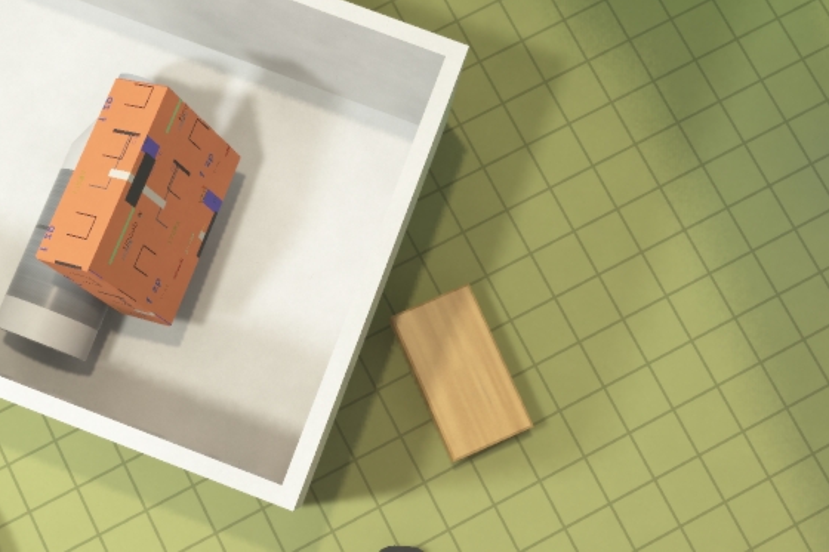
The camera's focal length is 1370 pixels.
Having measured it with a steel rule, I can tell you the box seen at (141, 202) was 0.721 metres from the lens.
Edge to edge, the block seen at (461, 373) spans 0.05 metres.
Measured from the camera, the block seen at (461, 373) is 0.781 metres away.
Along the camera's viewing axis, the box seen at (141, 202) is 0.721 metres out.
